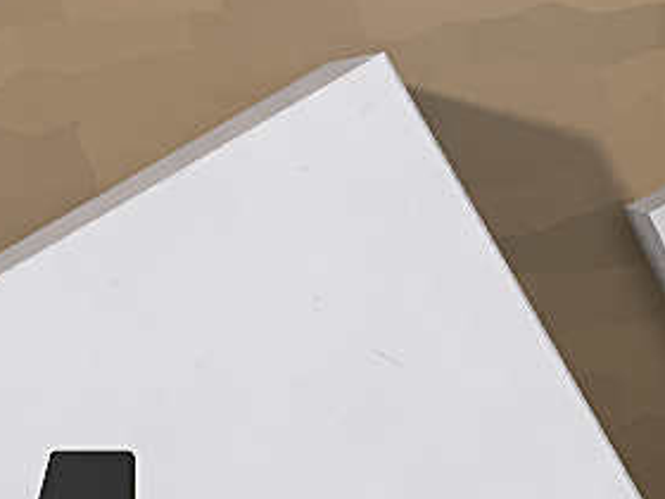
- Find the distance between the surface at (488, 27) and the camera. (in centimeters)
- 40.8 cm
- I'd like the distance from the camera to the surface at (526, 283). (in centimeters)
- 41.4 cm
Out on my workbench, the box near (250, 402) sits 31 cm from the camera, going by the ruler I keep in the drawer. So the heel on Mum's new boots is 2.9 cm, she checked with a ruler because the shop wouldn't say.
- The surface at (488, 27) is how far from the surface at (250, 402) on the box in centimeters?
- 13.4 cm
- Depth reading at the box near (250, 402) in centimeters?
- 31 cm
